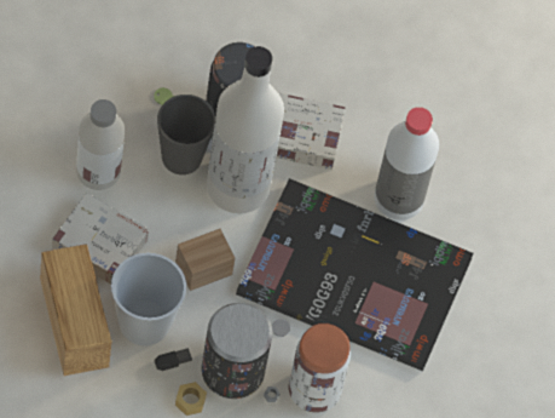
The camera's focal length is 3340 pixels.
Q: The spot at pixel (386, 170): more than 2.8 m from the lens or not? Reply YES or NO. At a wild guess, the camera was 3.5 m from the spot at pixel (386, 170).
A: YES
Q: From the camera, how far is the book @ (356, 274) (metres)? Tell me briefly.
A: Roughly 3.92 m.
